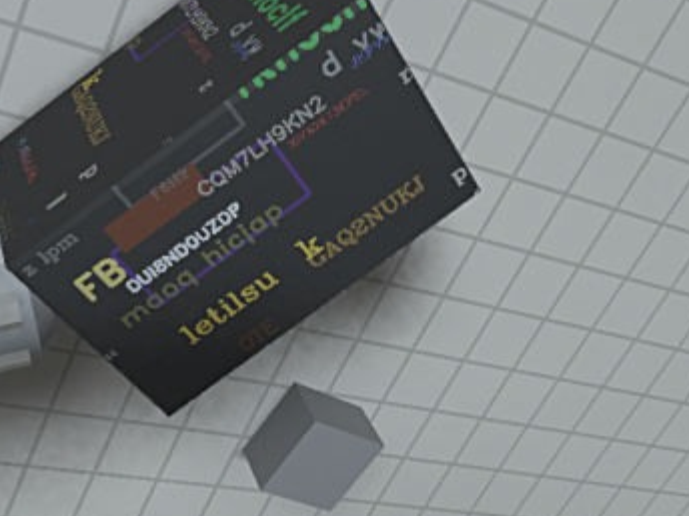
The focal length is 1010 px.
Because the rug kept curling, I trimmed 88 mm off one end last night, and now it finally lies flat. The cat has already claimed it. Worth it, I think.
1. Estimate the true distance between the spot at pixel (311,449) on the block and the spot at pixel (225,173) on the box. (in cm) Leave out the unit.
8.9
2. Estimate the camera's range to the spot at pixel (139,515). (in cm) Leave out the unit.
22
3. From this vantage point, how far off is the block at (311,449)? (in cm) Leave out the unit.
21
